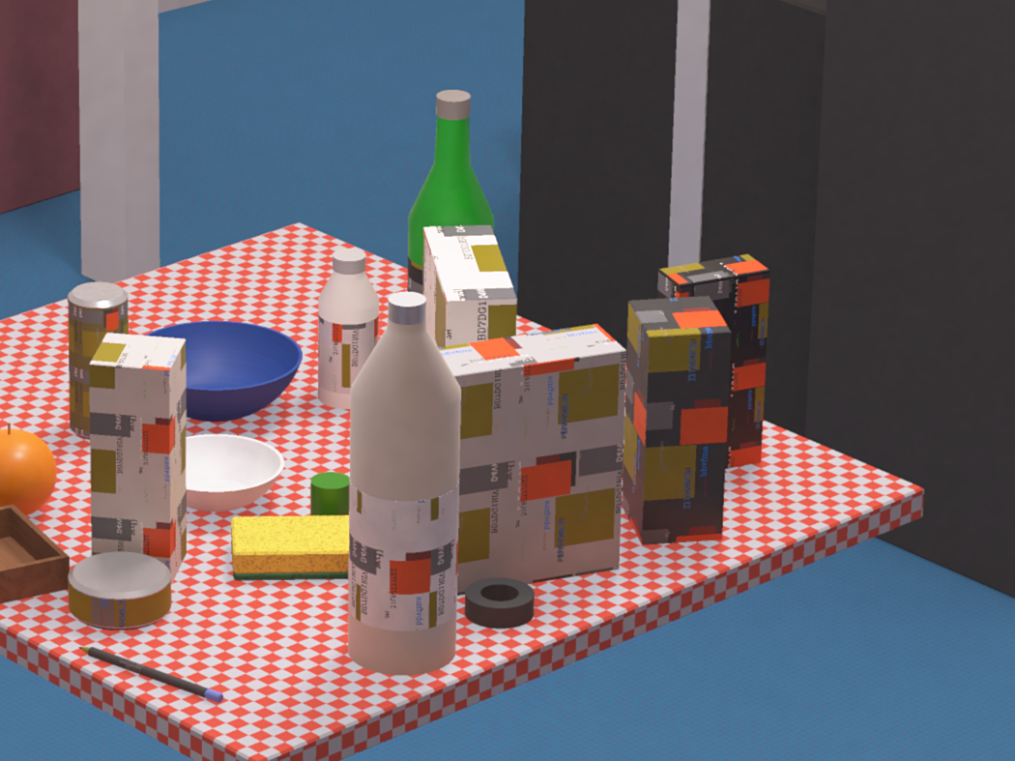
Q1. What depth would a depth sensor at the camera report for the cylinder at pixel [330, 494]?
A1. 4.31 metres

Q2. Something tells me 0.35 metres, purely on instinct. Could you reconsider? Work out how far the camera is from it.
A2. 4.31 metres

